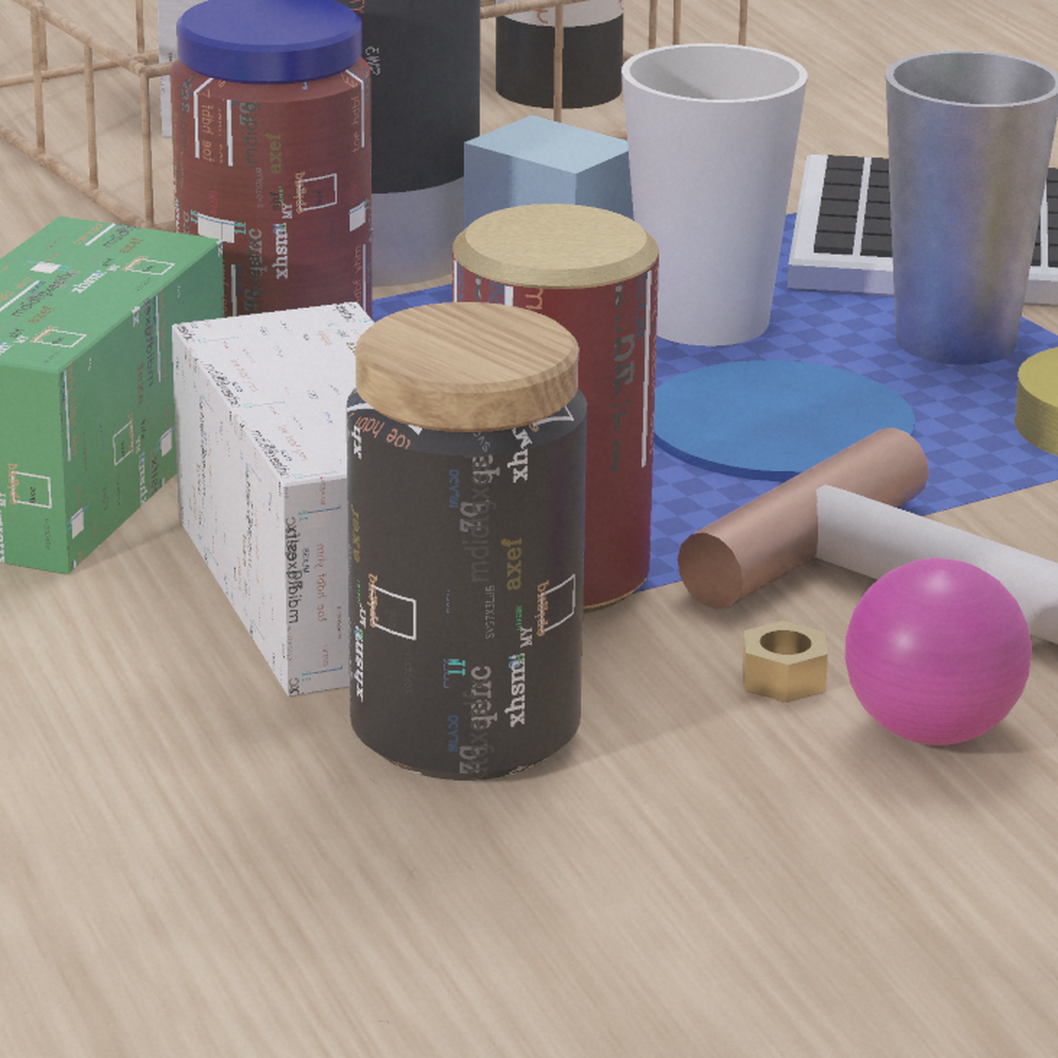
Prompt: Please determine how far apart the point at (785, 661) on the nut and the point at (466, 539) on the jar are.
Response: 13.3 centimeters.

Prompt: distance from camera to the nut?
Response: 103.9 centimeters.

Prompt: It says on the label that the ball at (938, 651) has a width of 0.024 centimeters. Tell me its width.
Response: About 5.6 centimeters, going by the photo. Is 0.024 centimeters a typo?

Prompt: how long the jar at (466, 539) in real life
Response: 14.1 centimeters.

